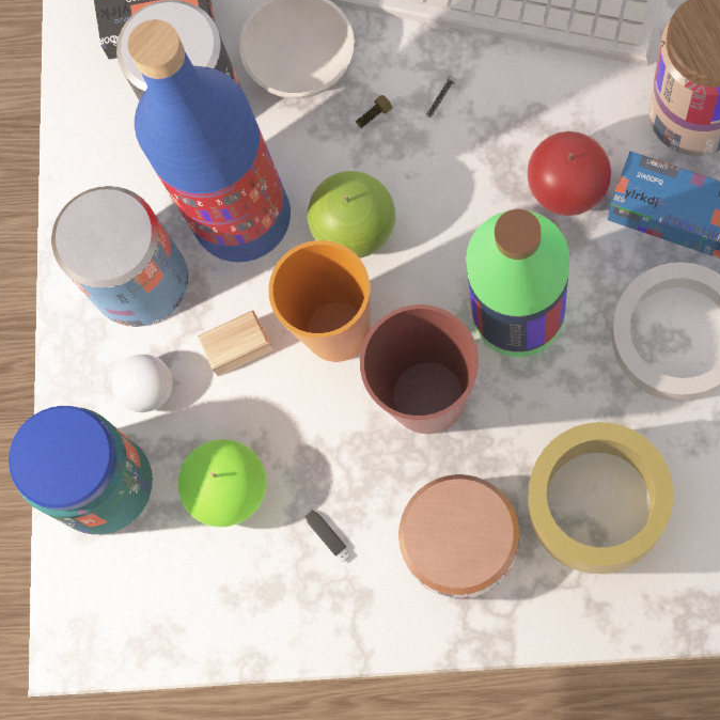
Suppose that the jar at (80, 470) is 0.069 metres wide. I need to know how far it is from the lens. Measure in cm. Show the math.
Actual size ≈ 6.9 cm (given)
Edges: (54, 518), (107, 420)
Size in the image = √((107 − 54)² + (518 − 420)²) = 111 px
Focal length ≈ 1610 px
Distance from the camera = focal length × actual size / size in the image = 1610 × 6.9 / 111 = 100.1 cm
